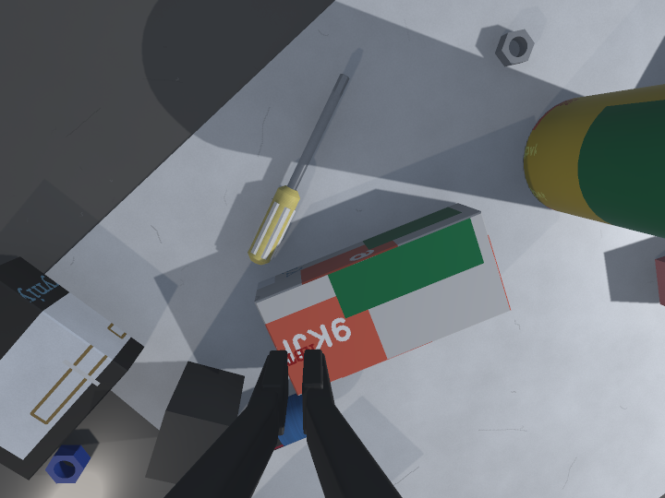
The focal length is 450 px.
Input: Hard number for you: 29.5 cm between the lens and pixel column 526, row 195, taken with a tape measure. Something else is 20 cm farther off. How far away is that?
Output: 49.5 cm
